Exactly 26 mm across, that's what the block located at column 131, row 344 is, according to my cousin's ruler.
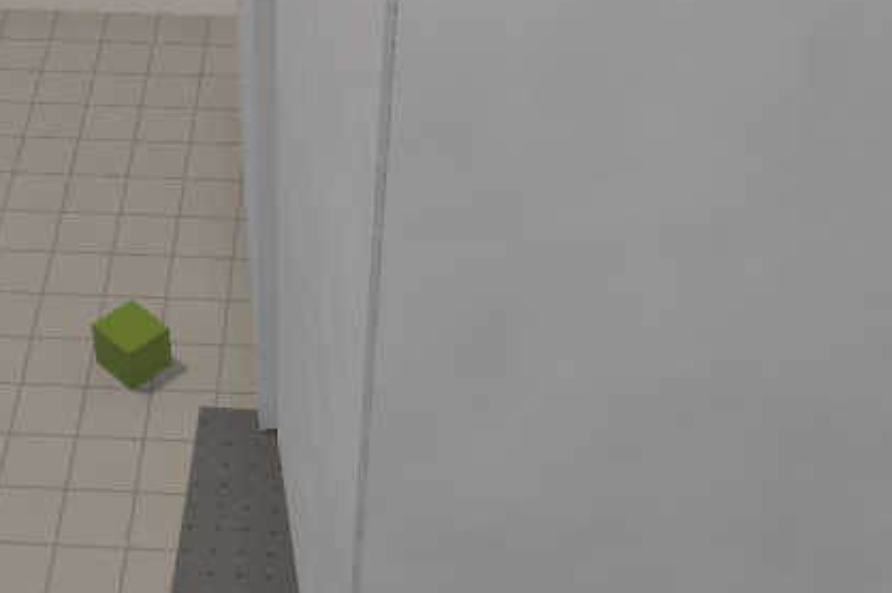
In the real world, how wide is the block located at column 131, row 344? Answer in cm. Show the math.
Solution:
True span = 2.6 cm, as given
Answer: 2.6 cm
